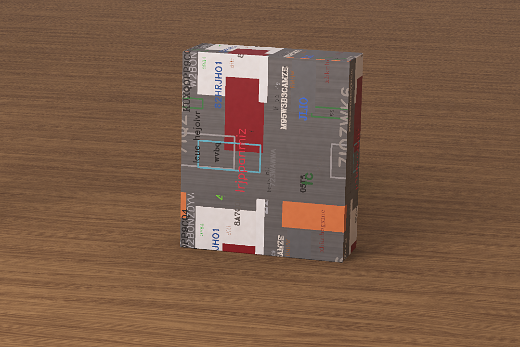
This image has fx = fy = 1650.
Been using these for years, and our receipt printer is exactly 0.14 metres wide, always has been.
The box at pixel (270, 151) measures 0.17 metres across.
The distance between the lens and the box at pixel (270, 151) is 1.58 metres.
